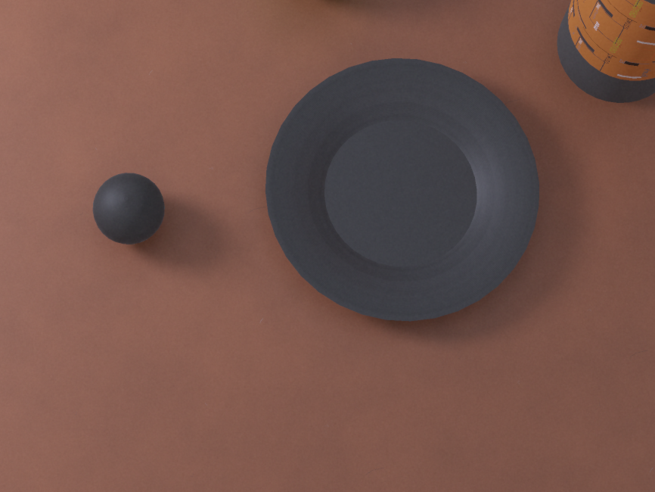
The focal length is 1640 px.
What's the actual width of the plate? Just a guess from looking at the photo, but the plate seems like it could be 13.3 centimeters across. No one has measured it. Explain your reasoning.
Depth ≈ 98.6 cm
Edges: (265, 189), (538, 189)
Span in the image = 538 − 265 = 273 px
Actual span = depth × span in the image / focal length = 98.6 × 273 / 1640 = 16.4 cm
